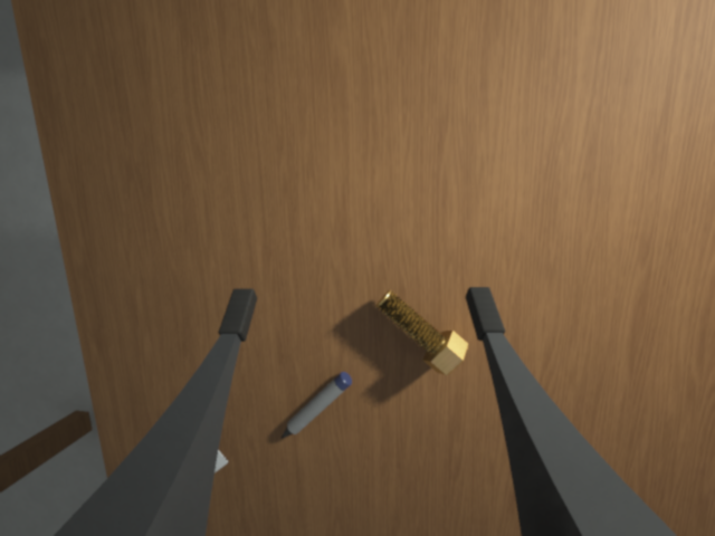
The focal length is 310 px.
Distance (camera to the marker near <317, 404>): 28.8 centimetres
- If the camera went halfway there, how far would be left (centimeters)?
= 14.4
